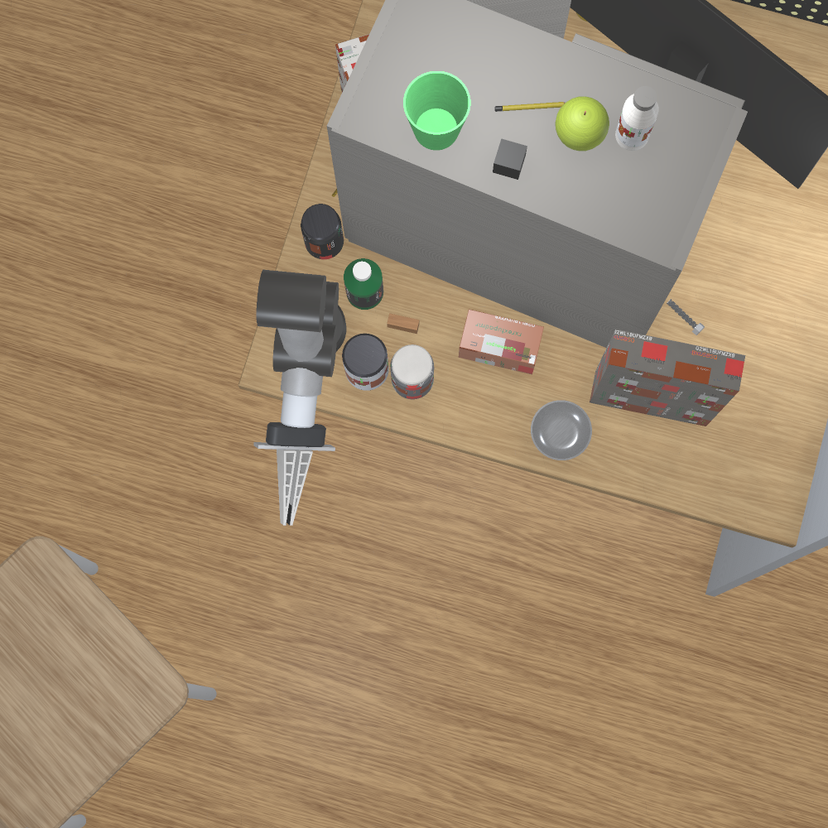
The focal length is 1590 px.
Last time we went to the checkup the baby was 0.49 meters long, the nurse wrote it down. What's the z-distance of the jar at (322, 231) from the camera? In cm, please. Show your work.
True span ≈ 6.4 cm
Edge pixels: (302, 234), (341, 228)
Span in pixels = √((341 − 302)² + (234 − 228)²) = 39 px
Distance = focal length × true span ÷ span in pixels = 1590 × 6.4 ÷ 39 = 260.9 cm
